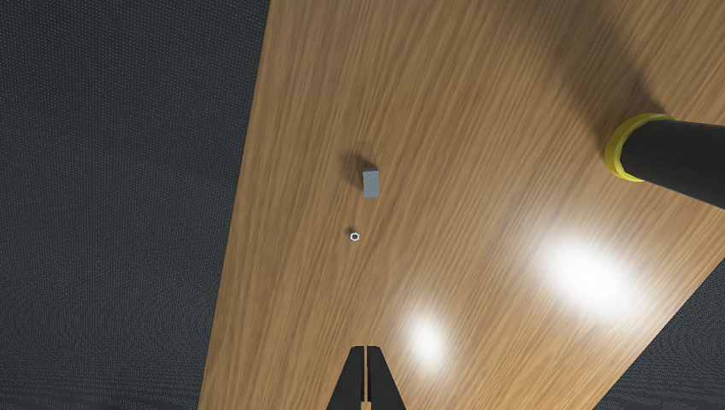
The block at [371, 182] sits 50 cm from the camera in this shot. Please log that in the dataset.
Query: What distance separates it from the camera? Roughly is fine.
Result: The camera is 50 cm from the block at [371, 182].
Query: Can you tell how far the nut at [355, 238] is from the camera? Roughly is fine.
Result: The camera is 56 cm from the nut at [355, 238].
